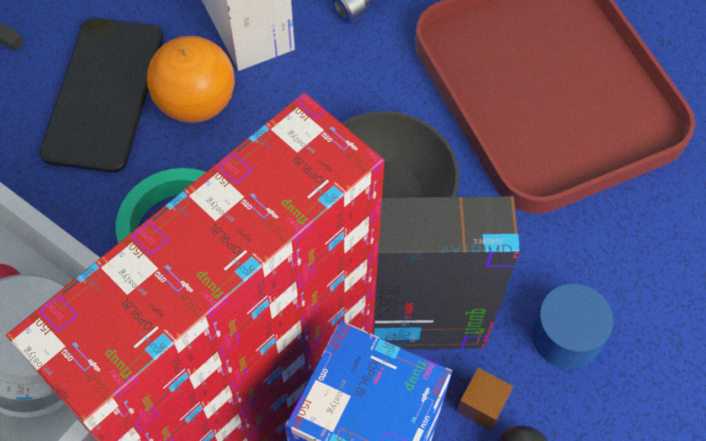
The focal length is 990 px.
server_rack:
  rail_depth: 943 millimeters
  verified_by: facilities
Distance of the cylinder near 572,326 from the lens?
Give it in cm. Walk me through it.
Real span ≈ 5.2 cm
Edge pixels: (541, 306), (602, 346)
Span in the image = √((602 − 541)² + (346 − 306)²) = 73 px
Distance = focal length × real span ÷ span in the image = 990 × 5.2 ÷ 73 = 70.5 cm
